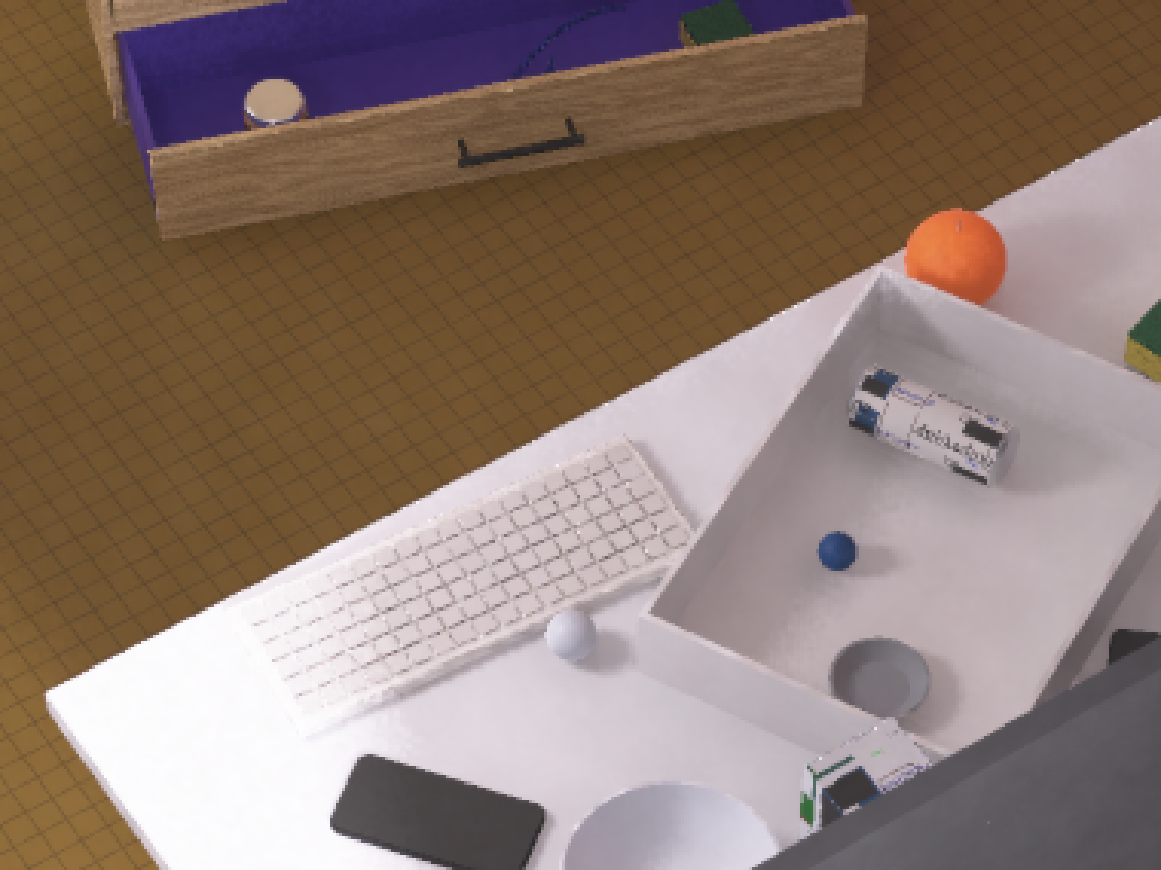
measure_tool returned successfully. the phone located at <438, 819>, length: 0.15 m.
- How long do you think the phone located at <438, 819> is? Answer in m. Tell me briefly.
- The overall length of the phone located at <438, 819> works out to 0.15 m.
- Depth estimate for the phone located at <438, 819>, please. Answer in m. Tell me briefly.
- Relative to the camera, the phone located at <438, 819> sits at a depth of 3.23 m.
